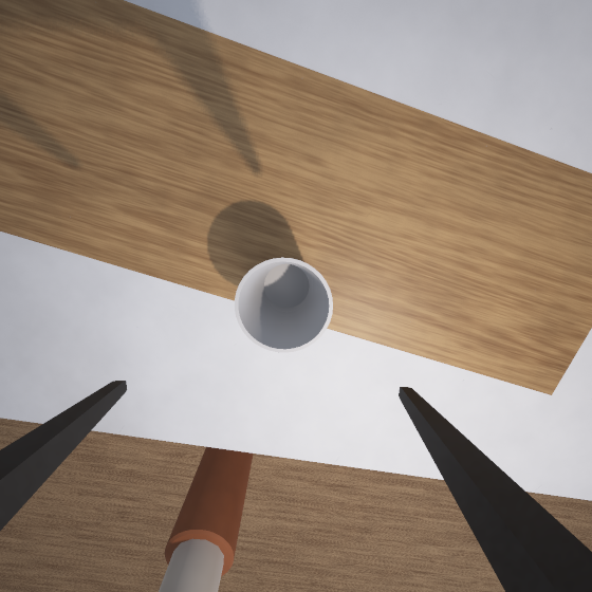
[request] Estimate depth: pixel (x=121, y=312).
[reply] 11.9 inches
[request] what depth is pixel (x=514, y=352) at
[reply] 12.4 inches
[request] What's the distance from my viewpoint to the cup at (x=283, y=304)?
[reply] 11.6 inches
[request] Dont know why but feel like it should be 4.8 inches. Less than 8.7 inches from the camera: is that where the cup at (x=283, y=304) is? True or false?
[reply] false
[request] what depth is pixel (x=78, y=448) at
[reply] 42.5 inches
